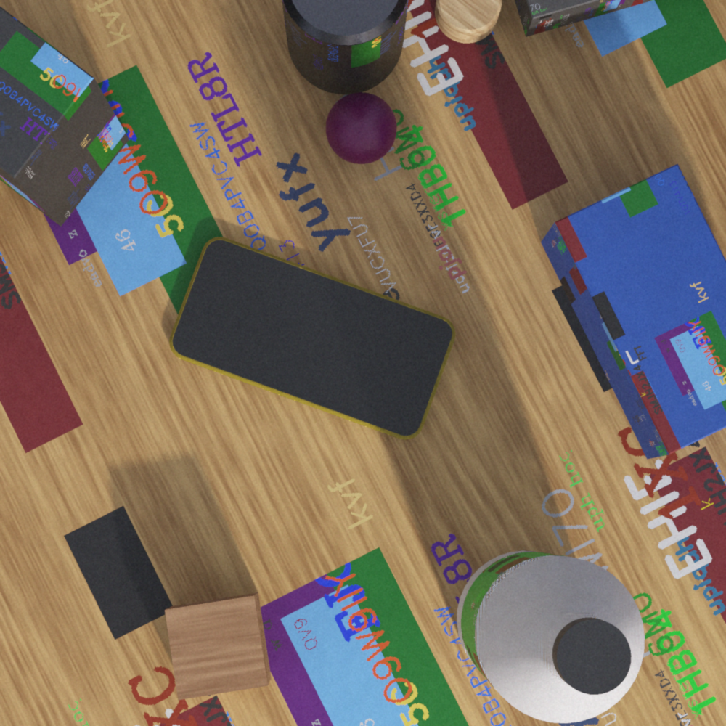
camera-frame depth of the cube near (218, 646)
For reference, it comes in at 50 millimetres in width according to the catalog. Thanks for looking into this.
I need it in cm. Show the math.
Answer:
Real size ≈ 5.0 cm, as given
Edge pixels: (171, 653), (264, 638)
Size in pixels = sqrt((264 - 171)^2 + (653 - 638)^2) = 94 px
Focal length ≈ 1930 px
Depth = focal length * real size / size in pixels = 1930 * 5.0 / 94 = 102.7 cm
